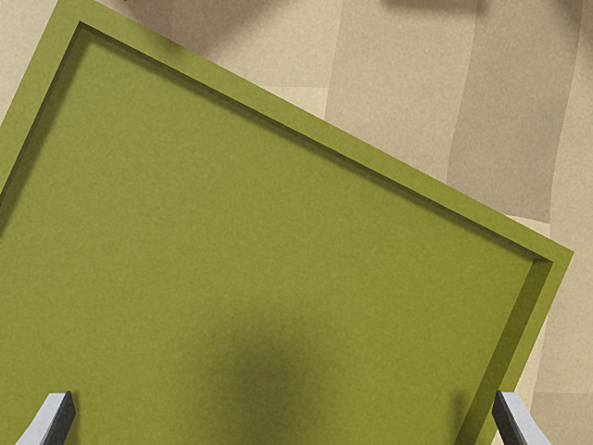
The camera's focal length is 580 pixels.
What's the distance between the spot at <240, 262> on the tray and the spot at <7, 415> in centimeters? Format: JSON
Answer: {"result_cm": 6.7}
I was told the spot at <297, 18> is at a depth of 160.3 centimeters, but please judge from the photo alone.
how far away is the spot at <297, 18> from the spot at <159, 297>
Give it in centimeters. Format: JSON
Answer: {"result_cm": 8.2}
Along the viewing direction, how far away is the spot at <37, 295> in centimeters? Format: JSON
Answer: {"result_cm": 14.1}
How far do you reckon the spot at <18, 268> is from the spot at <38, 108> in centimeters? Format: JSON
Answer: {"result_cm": 3.9}
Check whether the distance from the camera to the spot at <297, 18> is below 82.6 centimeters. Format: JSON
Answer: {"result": true}
